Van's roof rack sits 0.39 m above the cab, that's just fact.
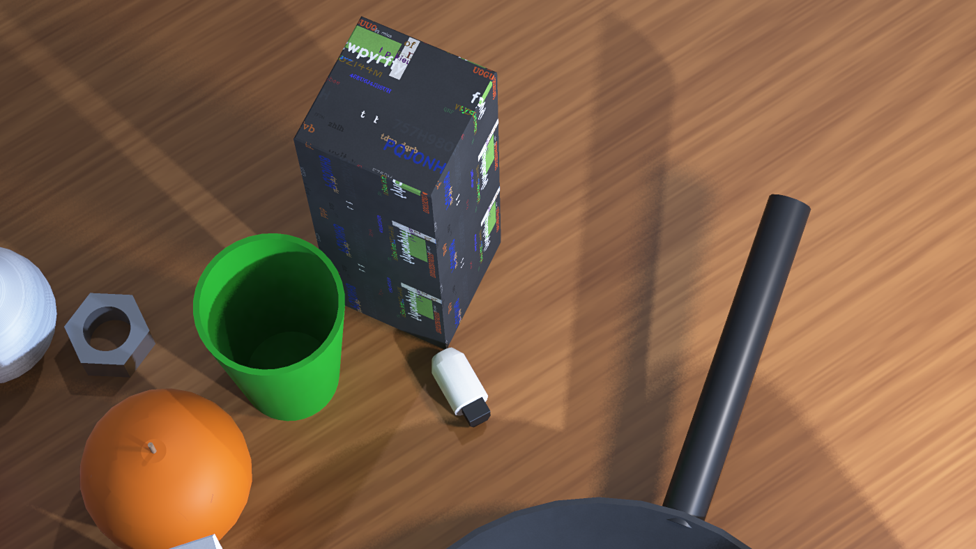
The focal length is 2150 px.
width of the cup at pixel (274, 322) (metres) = 0.07
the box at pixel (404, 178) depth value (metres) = 0.943
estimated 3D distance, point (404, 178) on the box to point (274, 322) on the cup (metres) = 0.199
